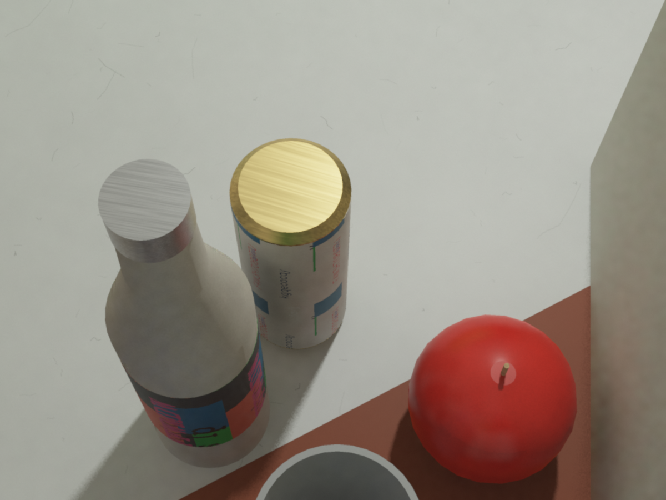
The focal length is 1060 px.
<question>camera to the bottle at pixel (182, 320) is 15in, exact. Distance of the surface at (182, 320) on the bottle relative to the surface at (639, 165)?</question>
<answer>Roughly 9in.</answer>
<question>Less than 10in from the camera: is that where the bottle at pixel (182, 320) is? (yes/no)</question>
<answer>No.</answer>
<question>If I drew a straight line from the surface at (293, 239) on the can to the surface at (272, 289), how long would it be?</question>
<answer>Roughly 2in.</answer>
